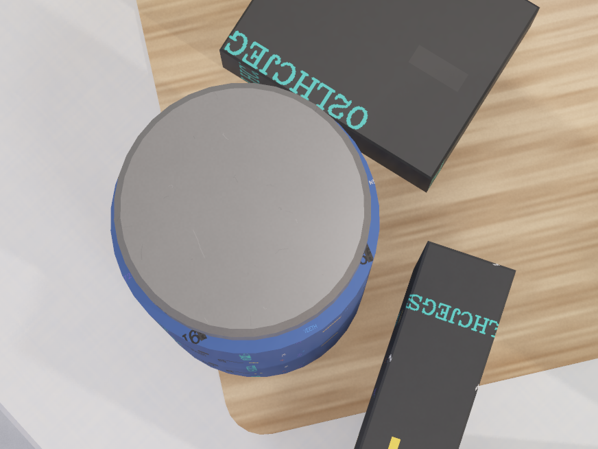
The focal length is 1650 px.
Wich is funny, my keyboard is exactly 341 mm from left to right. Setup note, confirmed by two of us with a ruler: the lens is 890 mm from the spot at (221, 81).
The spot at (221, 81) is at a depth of 890 mm.
